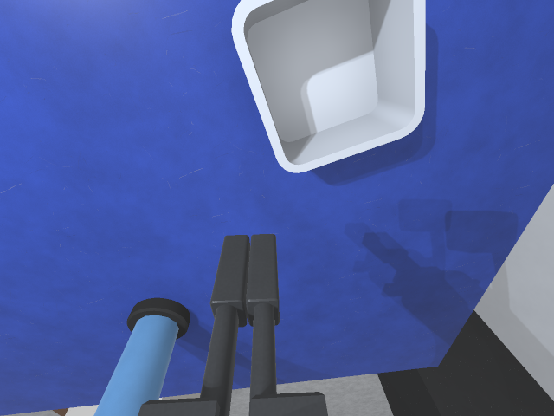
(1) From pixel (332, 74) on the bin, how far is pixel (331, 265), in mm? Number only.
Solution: 249
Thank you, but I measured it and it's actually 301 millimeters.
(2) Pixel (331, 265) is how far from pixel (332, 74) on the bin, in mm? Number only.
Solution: 301
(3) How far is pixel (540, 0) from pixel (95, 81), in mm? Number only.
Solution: 467
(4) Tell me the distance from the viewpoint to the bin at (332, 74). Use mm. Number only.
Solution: 257
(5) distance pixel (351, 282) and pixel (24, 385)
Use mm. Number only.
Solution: 806
